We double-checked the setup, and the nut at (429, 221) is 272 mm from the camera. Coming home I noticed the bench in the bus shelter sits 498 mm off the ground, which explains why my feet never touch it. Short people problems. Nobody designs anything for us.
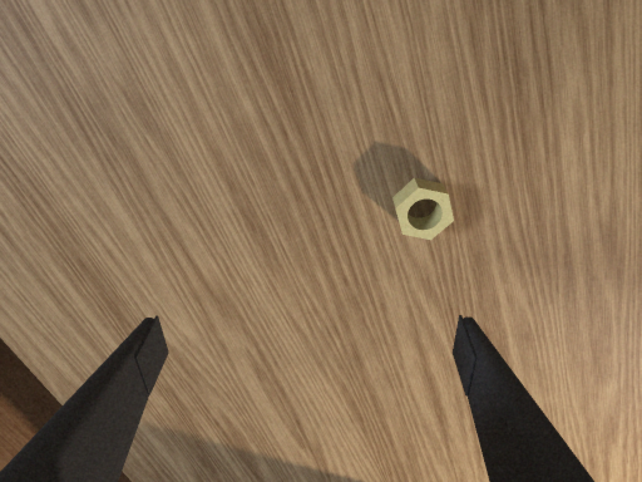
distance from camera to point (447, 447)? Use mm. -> 391
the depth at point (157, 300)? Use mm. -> 322
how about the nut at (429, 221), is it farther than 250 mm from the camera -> Yes
